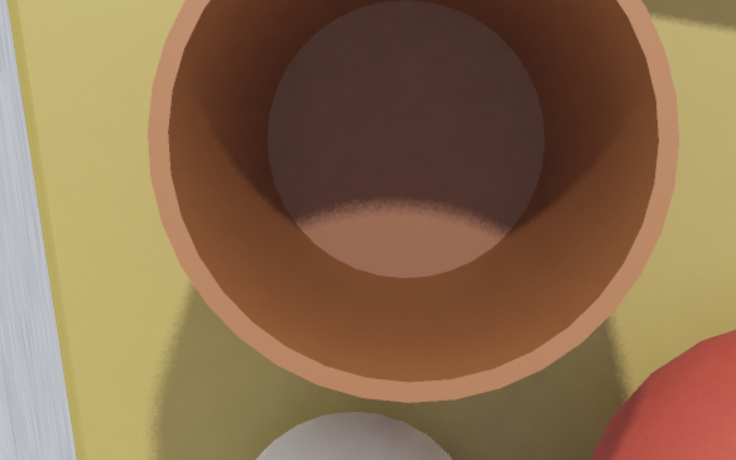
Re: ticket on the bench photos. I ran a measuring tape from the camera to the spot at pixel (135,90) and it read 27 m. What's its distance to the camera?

27 m can't be right. It looks like about 26.8 inches.

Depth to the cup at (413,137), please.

26.7 inches

